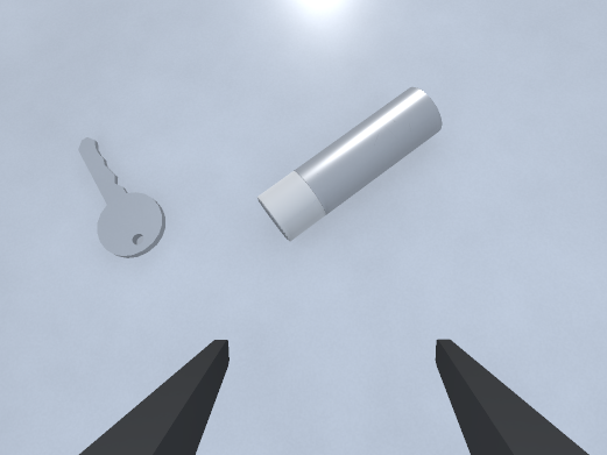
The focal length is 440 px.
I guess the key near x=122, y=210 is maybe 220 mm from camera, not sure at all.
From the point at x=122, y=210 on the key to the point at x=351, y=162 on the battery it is 83 mm.
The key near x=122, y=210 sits 160 mm from the camera.
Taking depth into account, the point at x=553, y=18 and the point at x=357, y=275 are 128 mm apart.
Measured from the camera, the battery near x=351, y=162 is 139 mm away.
